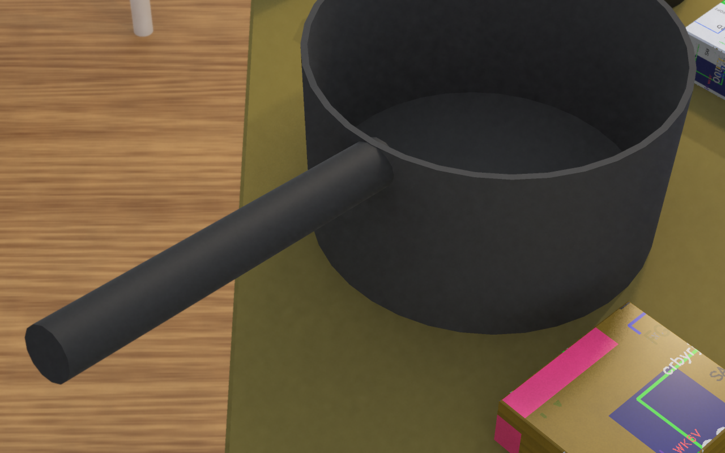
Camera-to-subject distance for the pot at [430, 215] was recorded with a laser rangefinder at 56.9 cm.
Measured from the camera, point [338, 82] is 67.4 cm away.
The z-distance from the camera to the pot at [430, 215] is 56.9 cm.
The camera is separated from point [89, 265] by 172.9 cm.
